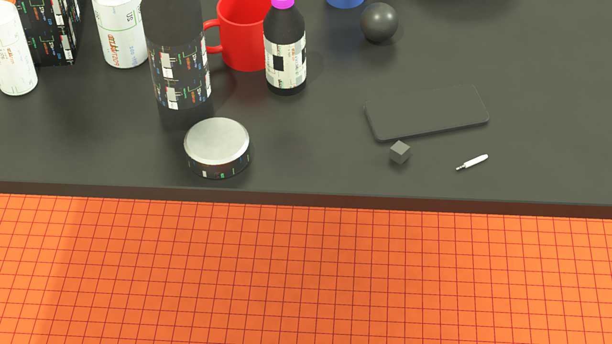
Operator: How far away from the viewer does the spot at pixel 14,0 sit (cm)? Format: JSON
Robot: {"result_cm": 262}
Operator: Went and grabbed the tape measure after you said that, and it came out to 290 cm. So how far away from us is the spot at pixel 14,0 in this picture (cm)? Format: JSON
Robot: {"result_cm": 290}
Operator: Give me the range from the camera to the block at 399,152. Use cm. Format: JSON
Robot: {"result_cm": 145}
